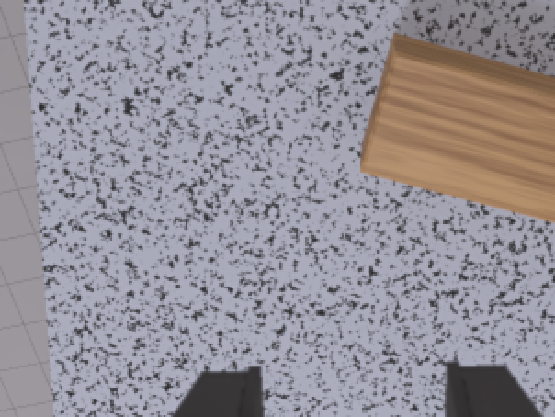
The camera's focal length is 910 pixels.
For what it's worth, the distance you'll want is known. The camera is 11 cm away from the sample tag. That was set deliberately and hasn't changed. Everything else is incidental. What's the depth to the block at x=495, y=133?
19.2 cm.
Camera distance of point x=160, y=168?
22.4 cm.
